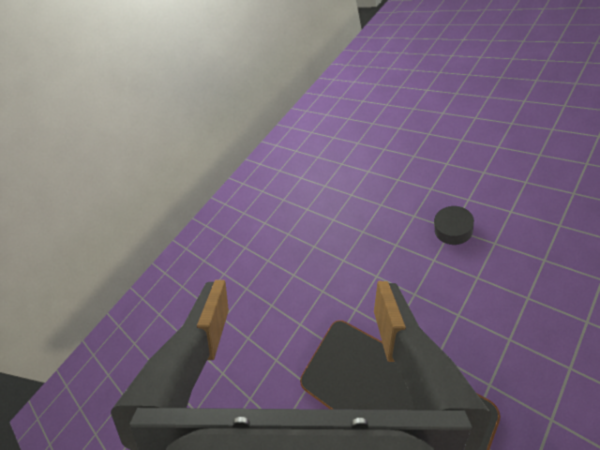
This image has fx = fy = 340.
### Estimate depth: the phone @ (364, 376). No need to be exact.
31 cm

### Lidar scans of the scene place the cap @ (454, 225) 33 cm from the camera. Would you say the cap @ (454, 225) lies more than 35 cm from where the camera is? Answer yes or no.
no

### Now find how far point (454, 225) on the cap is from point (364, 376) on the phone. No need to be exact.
16 cm

